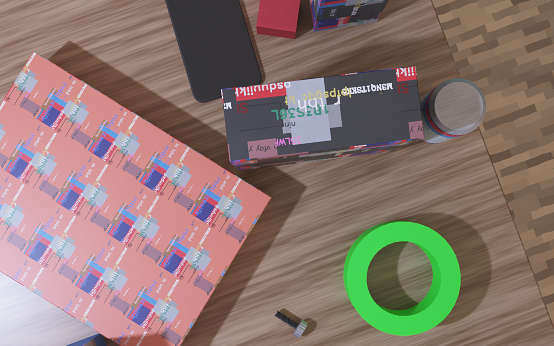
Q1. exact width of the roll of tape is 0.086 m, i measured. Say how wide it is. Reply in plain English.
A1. 0.086 m

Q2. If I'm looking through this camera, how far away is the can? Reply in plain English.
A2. 0.626 m from the camera.

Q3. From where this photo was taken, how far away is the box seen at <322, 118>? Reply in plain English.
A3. The camera is 0.576 m from the box seen at <322, 118>.

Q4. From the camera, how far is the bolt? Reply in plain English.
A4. 0.712 m from the camera.

